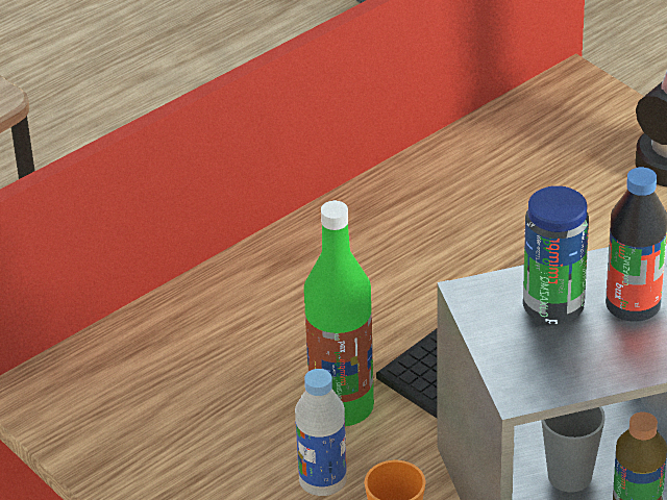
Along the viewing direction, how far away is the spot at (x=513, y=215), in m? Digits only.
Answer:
3.11
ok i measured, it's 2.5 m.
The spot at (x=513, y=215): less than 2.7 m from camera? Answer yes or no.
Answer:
Yes.
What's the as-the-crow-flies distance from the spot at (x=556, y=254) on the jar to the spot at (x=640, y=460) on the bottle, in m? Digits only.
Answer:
0.22
